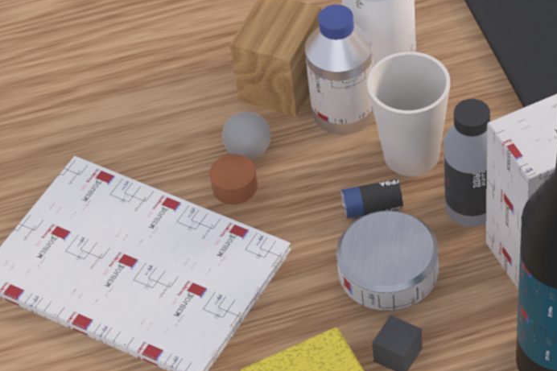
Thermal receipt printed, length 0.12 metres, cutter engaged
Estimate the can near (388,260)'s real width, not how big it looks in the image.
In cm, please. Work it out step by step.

Depth ≈ 139.6 cm
Edge pixels: (337, 260), (438, 260)
Apparent size = 438 − 337 = 101 px
Focal length ≈ 1690 px
True size = depth × apparent size ÷ focal length = 139.6 × 101 ÷ 1690 = 8.3 cm
